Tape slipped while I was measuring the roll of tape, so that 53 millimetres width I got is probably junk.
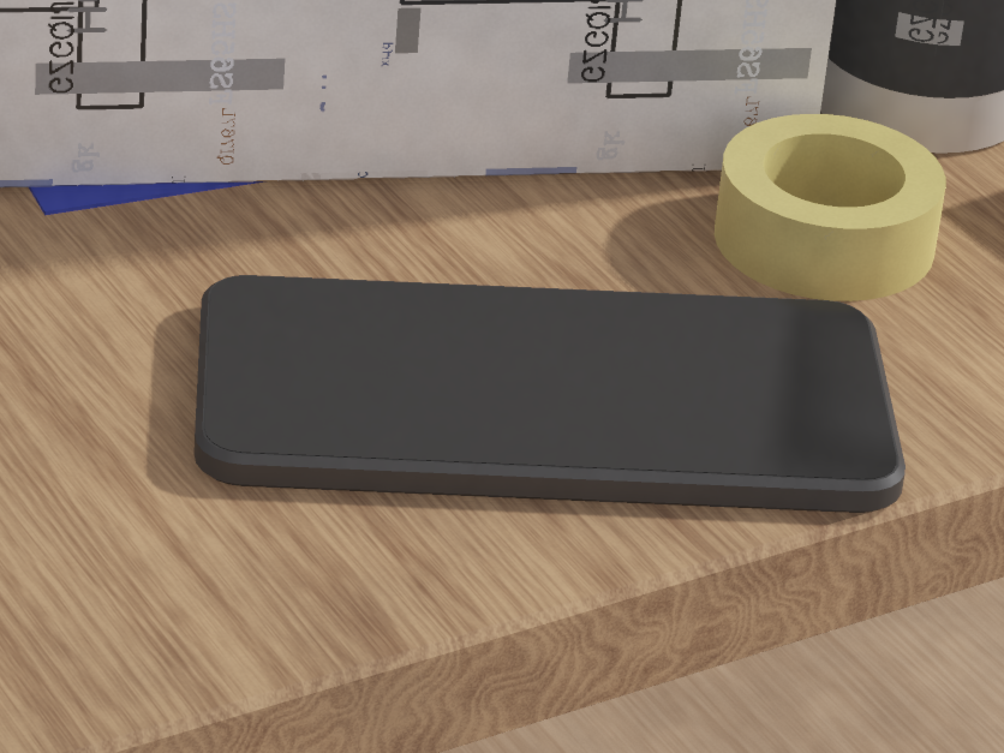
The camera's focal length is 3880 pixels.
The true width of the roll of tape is 49 millimetres.
